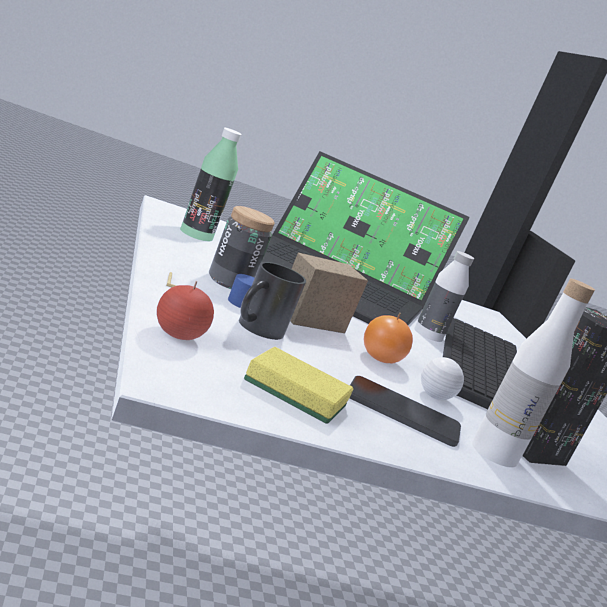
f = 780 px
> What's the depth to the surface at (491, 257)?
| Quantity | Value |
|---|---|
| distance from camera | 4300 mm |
4300 mm
